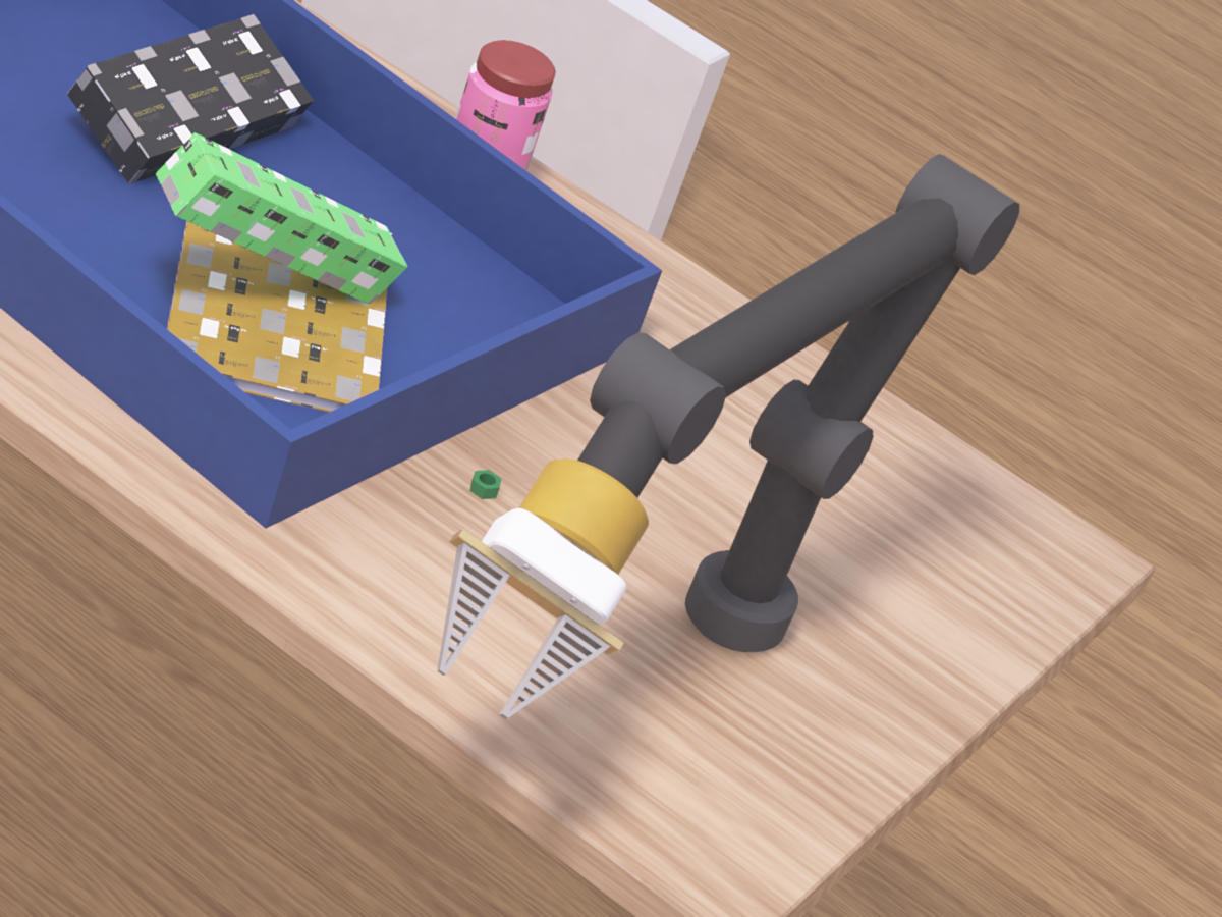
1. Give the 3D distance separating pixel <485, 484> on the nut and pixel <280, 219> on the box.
23 centimeters
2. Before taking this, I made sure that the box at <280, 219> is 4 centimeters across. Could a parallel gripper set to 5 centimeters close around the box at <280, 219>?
yes
